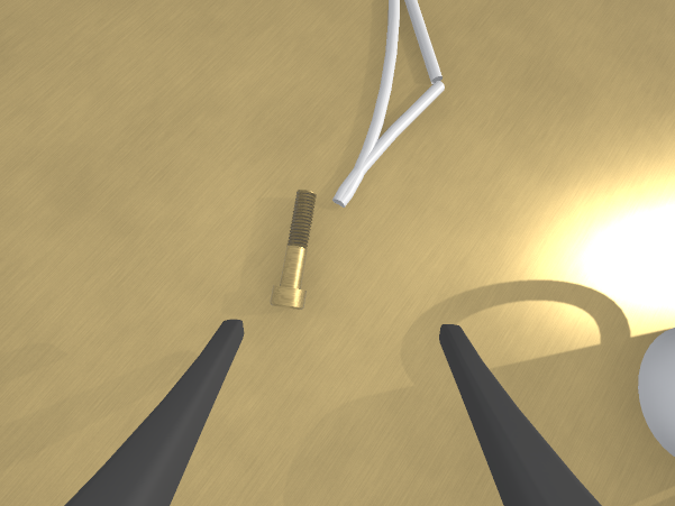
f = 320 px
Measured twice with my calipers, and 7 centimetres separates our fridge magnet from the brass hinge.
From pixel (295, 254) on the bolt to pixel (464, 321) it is 9 centimetres.
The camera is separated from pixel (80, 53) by 16 centimetres.
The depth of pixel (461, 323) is 16 centimetres.
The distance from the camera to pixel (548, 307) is 17 centimetres.
